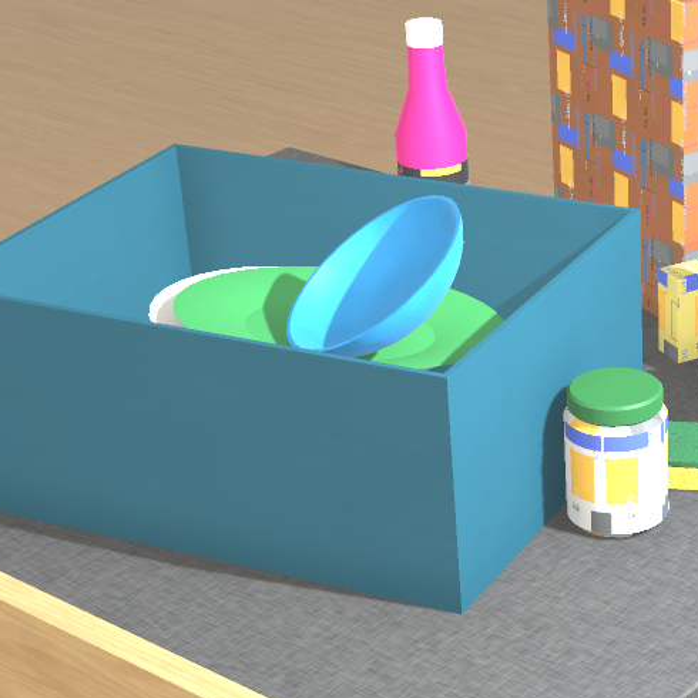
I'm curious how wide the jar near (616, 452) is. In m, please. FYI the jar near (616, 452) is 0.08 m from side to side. 0.08 m
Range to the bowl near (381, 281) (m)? 1.79 m
